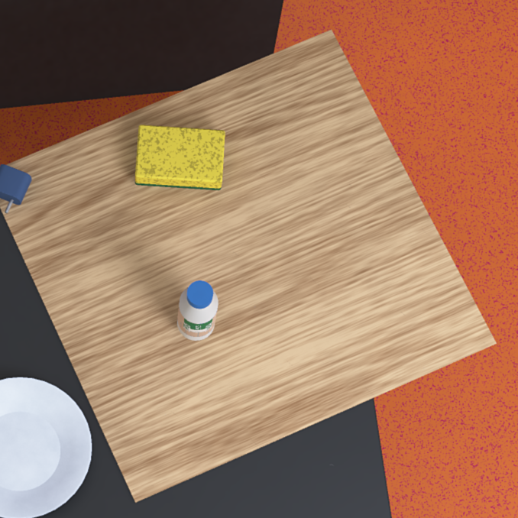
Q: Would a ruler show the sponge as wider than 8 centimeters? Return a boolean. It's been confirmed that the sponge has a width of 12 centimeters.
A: true
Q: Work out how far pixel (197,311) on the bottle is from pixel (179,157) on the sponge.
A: about 26 centimeters
